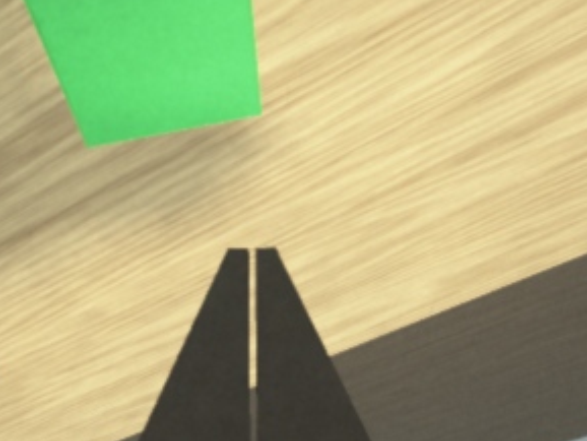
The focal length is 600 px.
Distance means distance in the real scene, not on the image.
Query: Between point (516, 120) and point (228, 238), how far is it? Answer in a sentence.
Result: As the crow flies, point (228, 238) to point (516, 120) is 4.9 in.
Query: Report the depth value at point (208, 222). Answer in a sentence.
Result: Seen from the camera, point (208, 222) lies at a depth of 9.7 in.
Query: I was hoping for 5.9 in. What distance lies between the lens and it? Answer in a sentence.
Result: In camera coordinates, point (208, 222) has a depth of 9.7 in.
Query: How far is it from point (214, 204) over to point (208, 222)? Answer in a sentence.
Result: Going straight from point (214, 204) to point (208, 222) covers 0.5 in.
